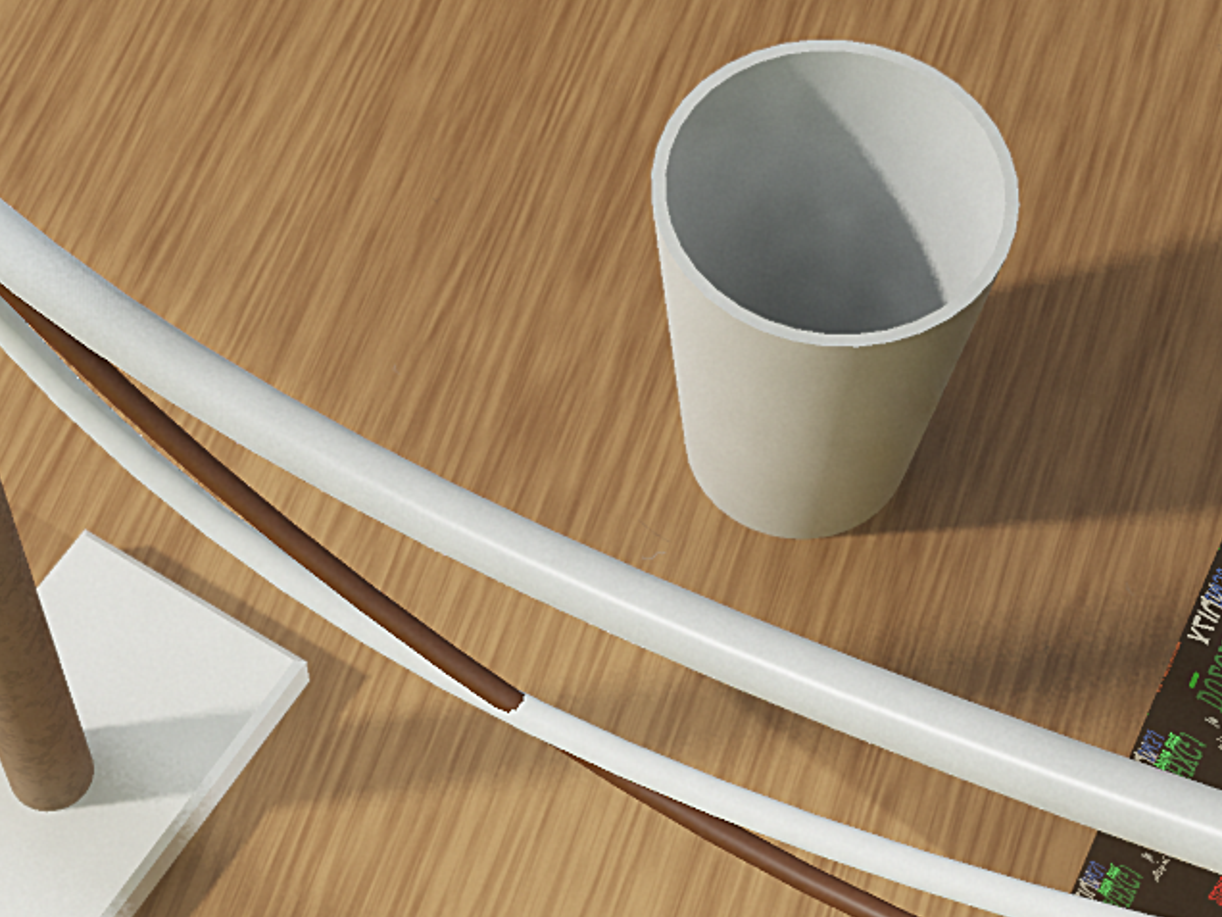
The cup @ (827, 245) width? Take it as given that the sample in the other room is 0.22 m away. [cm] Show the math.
Depth ≈ 67.4 cm
Edge pixels: (654, 210), (959, 352)
Span in pixels = √((959 - 654)² + (352 - 210)²) = 336 px
Focal length ≈ 3010 px
Actual span = depth · span in pixels / focal length = 67.4 · 336 / 3010 = 7.5 cm
